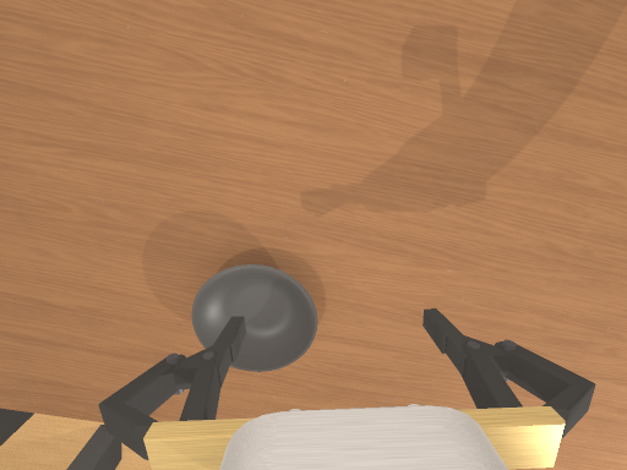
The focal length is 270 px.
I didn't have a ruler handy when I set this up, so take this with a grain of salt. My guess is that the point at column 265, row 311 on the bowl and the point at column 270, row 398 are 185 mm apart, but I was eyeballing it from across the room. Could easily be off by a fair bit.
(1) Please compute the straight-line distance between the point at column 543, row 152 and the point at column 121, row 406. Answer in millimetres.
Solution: 372
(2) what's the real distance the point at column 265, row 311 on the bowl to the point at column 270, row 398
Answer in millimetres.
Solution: 139
